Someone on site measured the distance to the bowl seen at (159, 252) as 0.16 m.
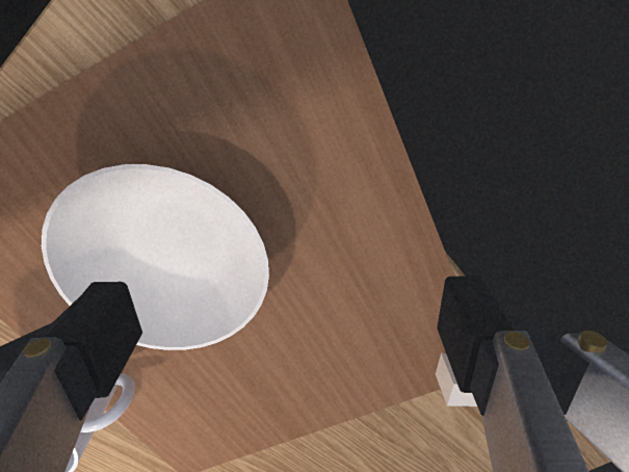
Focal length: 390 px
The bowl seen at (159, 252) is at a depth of 0.16 m.
